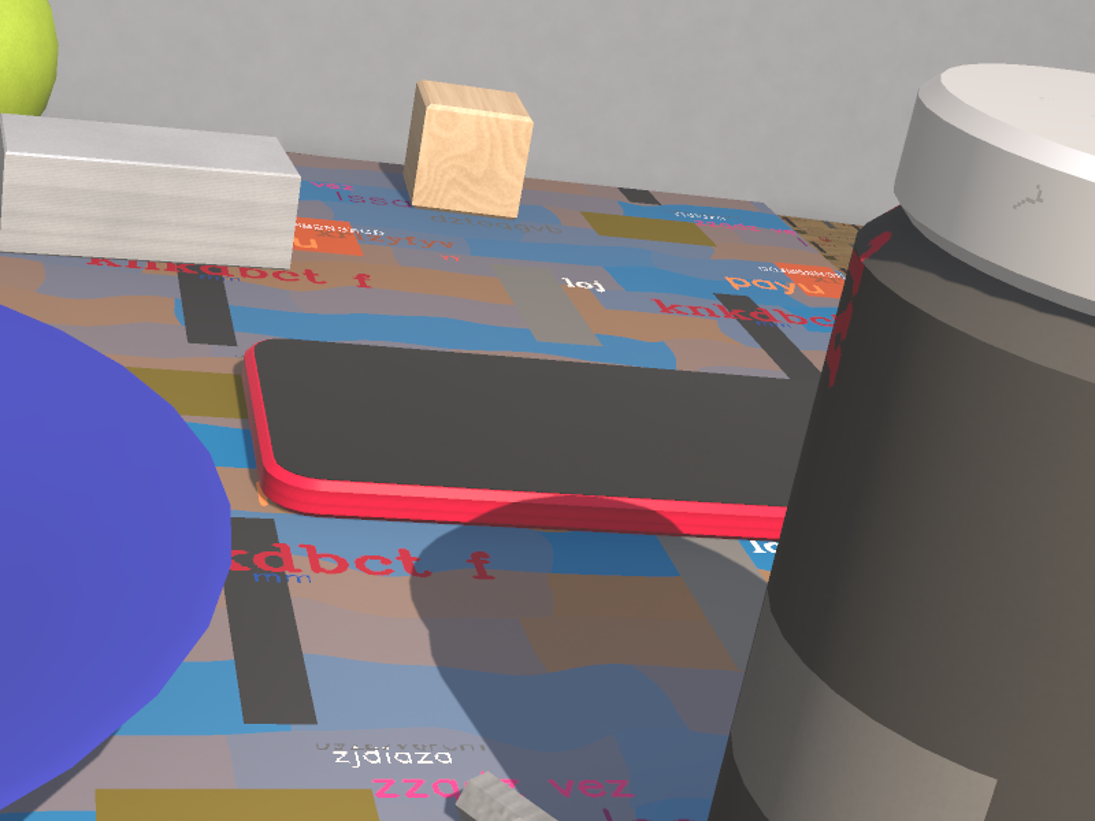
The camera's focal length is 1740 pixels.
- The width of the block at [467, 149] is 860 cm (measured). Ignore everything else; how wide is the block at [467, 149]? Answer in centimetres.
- 860 cm can't be right. It looks like about 3.8 cm.
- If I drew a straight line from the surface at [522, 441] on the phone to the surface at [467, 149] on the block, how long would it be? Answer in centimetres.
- 18.7 cm
